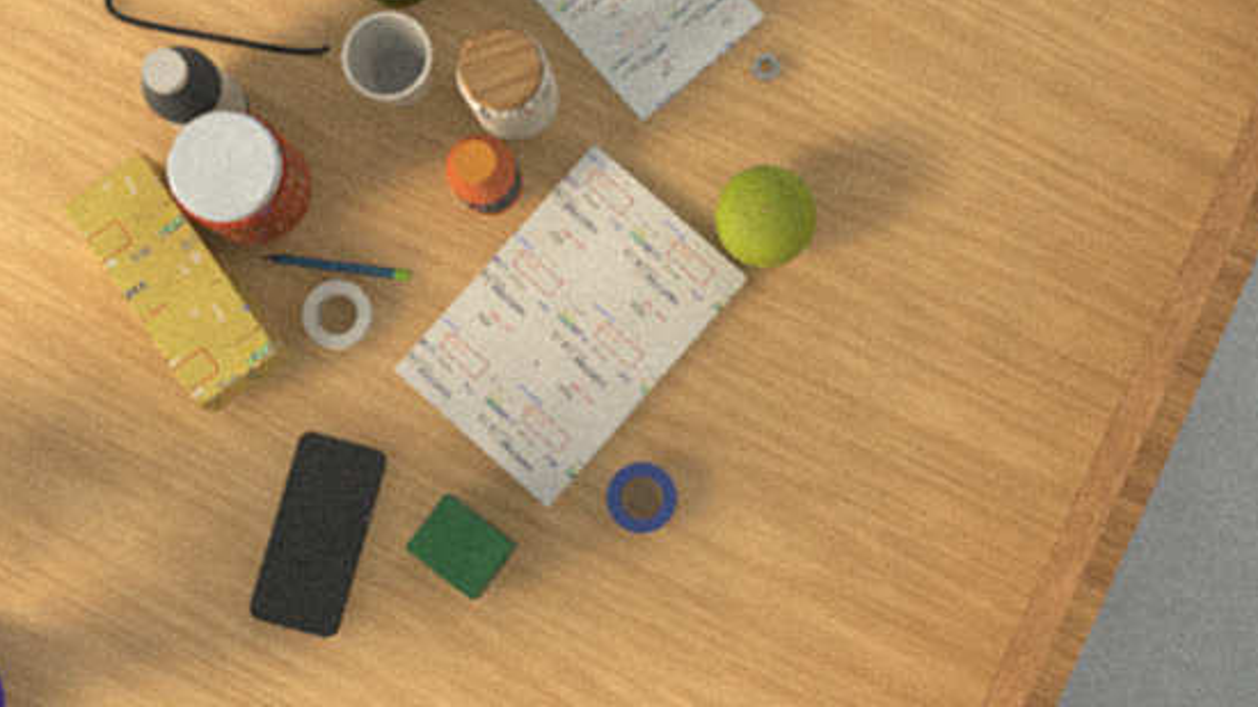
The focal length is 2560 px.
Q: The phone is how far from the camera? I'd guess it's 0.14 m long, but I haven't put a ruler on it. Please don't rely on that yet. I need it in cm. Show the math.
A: Real span ≈ 13.9 cm
Opposite edges: (291, 627), (345, 442)
Span in pixels = √((345 - 291)² + (627 - 442)²) = 193 px
Distance from the camera = focal length · real span / span in pixels = 2560 · 13.9 / 193 = 184.4 cm
